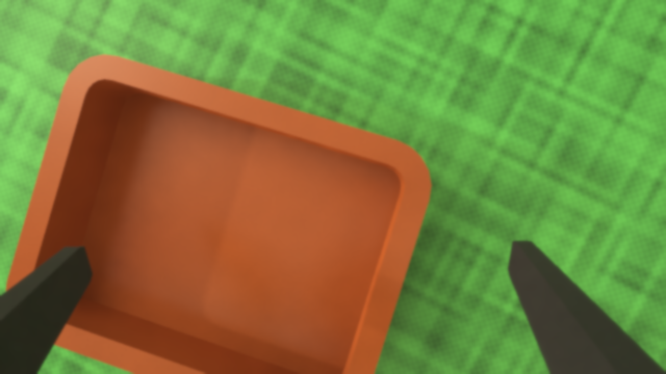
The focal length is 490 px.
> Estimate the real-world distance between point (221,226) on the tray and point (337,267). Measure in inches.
1.6
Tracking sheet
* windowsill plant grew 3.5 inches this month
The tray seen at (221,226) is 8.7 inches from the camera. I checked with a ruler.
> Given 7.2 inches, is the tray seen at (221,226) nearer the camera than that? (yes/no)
no
